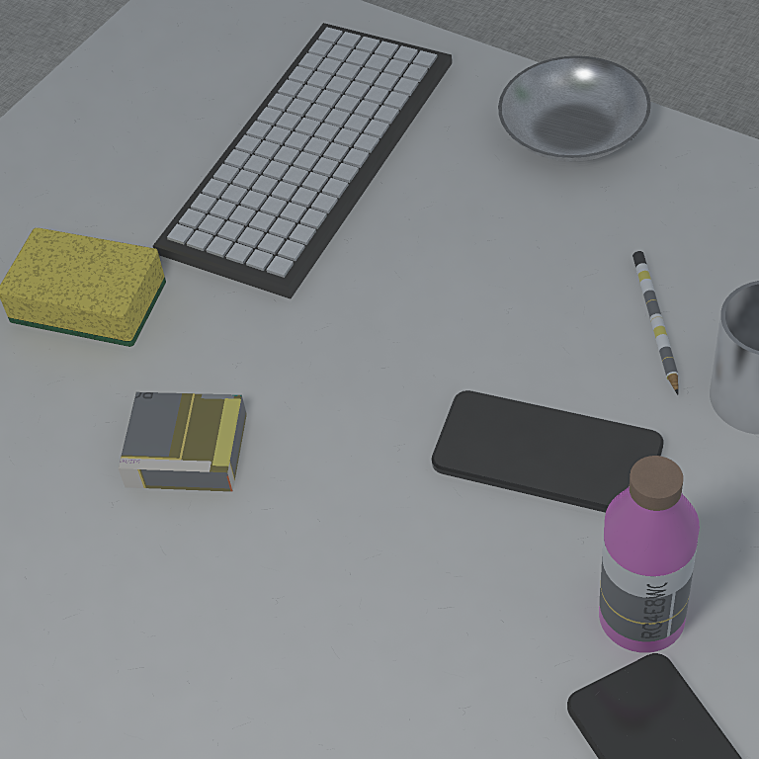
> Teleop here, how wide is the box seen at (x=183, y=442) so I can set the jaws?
86 mm
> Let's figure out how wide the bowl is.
123 mm
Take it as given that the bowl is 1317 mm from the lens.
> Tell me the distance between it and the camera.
1317 mm
